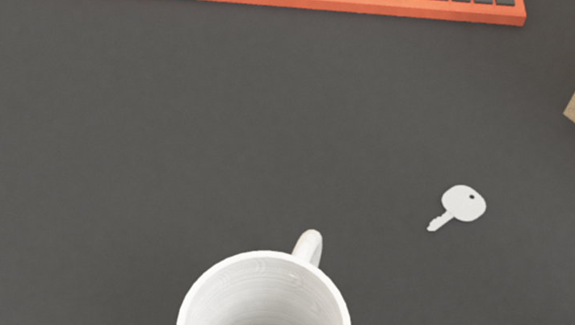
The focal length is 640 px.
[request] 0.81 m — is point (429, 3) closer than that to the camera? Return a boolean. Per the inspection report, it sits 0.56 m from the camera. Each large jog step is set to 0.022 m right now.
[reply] true
